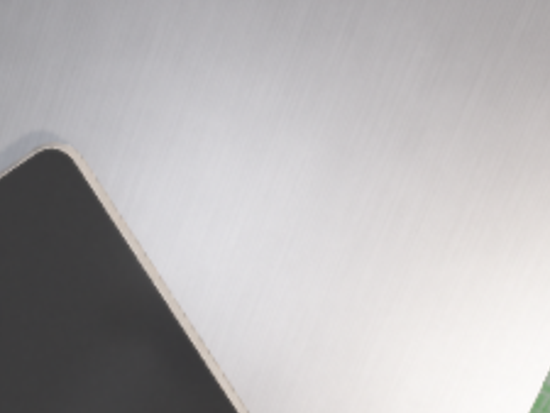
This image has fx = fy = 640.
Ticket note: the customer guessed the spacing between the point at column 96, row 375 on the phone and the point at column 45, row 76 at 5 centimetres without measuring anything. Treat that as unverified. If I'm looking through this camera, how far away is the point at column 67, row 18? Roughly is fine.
Maybe 20 centimetres.
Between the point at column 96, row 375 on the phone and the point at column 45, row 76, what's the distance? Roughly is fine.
approx 10 centimetres
